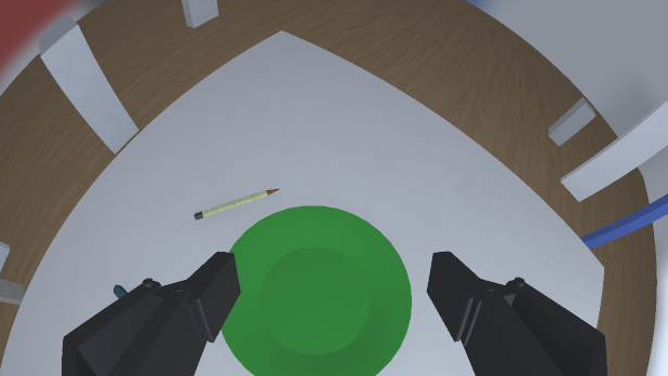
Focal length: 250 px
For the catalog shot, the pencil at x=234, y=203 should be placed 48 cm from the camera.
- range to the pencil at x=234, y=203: 35.9 cm
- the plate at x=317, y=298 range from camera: 32.5 cm
